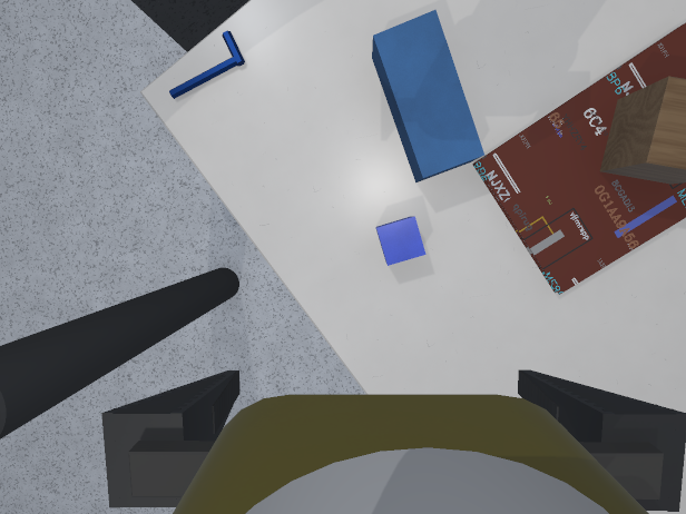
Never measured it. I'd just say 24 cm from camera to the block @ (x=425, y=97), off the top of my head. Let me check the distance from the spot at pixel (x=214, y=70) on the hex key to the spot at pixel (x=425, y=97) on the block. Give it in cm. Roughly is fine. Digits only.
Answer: 19
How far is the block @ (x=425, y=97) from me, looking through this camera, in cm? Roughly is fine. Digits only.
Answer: 32
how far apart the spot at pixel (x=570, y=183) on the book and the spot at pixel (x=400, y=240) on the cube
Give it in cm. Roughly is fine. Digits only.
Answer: 16
